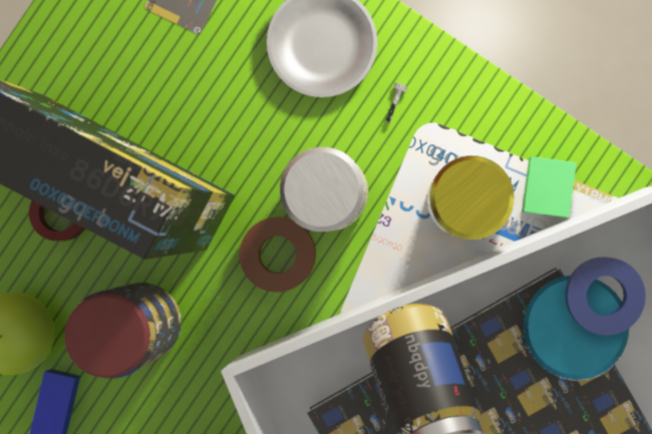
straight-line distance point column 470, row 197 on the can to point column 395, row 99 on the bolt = 15.5 centimeters
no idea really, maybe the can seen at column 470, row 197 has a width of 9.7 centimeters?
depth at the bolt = 118.5 centimeters
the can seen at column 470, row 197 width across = 6.7 centimeters
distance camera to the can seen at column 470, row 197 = 107 centimeters
